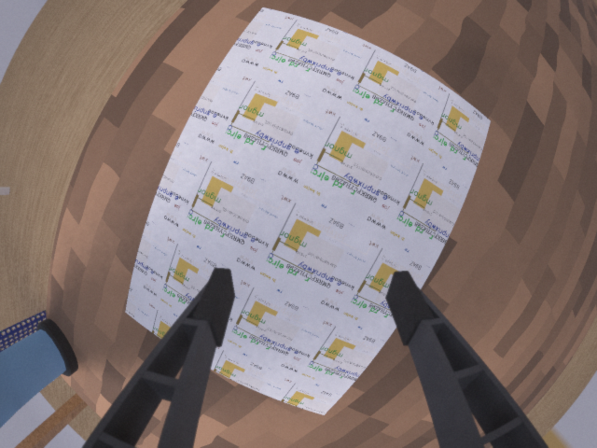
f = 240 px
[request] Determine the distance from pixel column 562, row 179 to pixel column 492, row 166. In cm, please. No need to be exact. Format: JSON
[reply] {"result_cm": 12}
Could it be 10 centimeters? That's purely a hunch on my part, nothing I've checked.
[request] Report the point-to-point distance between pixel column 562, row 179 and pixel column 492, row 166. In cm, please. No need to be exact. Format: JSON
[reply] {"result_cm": 12}
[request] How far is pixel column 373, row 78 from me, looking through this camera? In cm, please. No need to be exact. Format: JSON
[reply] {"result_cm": 14}
